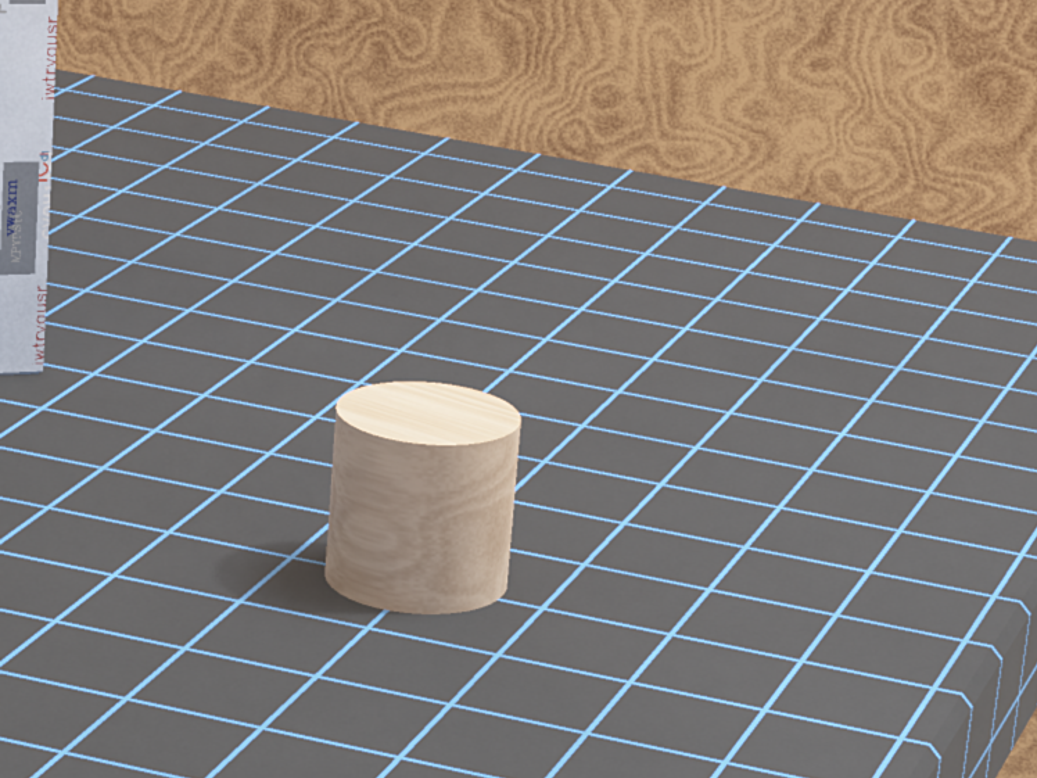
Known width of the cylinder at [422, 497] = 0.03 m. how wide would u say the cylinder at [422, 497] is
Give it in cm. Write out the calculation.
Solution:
Physical size ≈ 3.0 cm (your figure)
There's nothing to calculate: the width is 3.0 cm.
